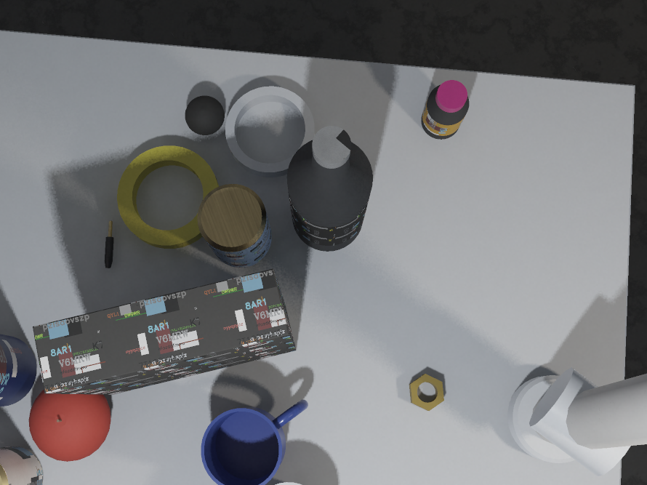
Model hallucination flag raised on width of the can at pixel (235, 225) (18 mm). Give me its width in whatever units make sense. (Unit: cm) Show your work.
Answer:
Distance ≈ 91.7 cm
Edges: (206, 240), (265, 210)
Apparent span = √((265 − 206)² + (240 − 210)²) = 66 px
Focal length ≈ 970 px
Actual span = distance × apparent span ÷ focal length = 91.7 × 66 ÷ 970 = 6.2 cm
